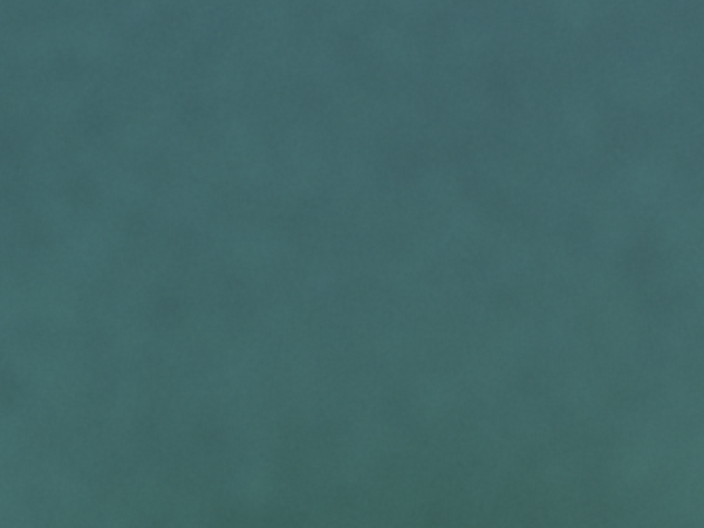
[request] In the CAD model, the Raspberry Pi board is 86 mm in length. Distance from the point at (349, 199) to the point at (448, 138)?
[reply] About 21 mm, straight-line.
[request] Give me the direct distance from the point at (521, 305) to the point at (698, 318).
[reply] My estimate is 41 mm.
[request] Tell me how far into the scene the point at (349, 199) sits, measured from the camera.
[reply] Roughly 381 mm from the viewpoint.
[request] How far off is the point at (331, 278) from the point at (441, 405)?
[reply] 44 mm or so.
